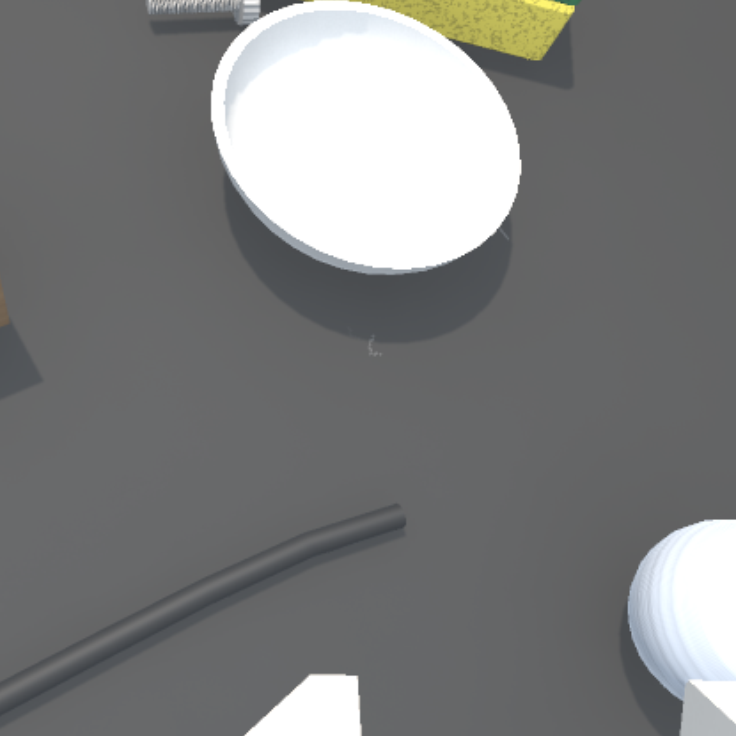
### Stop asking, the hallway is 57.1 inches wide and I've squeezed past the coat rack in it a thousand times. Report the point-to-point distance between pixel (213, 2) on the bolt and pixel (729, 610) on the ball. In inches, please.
7.8

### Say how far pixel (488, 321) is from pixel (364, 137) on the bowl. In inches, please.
2.4

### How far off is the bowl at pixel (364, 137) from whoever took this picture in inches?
9

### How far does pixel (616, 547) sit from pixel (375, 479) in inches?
2.5

